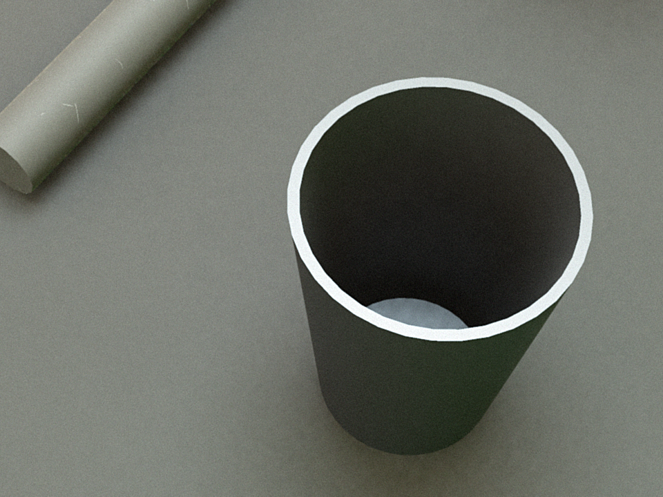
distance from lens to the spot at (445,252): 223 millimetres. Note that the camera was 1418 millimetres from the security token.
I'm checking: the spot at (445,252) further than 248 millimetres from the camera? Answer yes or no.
No.
